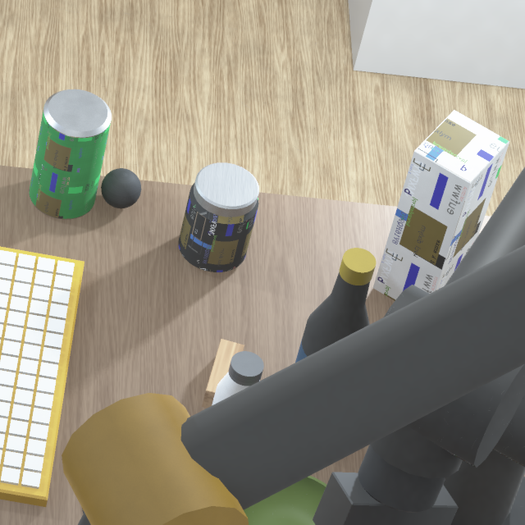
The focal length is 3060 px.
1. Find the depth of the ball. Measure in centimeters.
300 cm
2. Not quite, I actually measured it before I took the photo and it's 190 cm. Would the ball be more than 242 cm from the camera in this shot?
no
